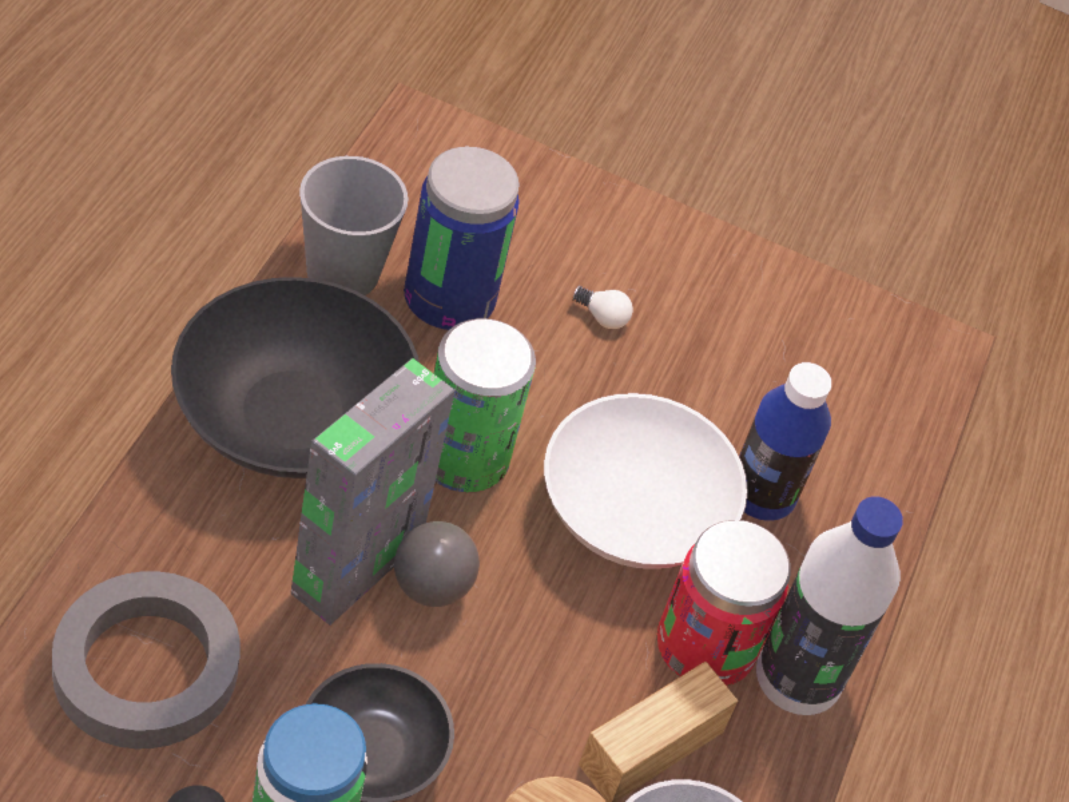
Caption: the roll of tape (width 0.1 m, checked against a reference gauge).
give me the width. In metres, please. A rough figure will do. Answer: For the roll of tape, the width is 0.1 m.
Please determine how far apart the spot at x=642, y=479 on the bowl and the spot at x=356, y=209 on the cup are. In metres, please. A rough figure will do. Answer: A straight line from the spot at x=642, y=479 on the bowl to the spot at x=356, y=209 on the cup would be 0.3 m long.
